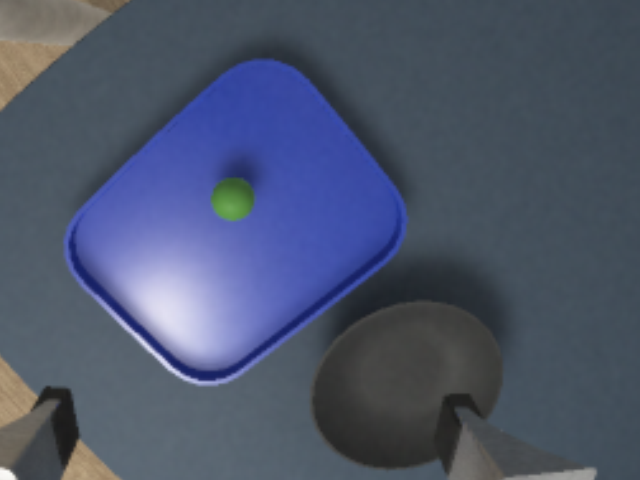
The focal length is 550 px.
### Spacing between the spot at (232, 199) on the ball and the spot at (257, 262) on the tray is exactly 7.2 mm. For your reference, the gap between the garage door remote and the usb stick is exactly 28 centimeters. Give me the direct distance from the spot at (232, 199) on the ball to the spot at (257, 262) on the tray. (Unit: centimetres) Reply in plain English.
That 7.2 mm doesn't fit this picture. I'd estimate 7.2 centimeters.

